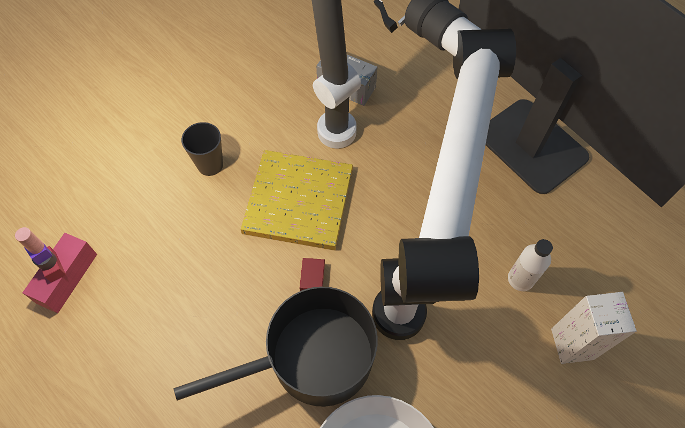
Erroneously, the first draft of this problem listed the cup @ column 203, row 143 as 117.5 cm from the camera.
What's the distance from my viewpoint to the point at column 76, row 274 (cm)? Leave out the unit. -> 125.7
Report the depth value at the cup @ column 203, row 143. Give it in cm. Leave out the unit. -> 138.2
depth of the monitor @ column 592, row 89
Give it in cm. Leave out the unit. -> 117.7
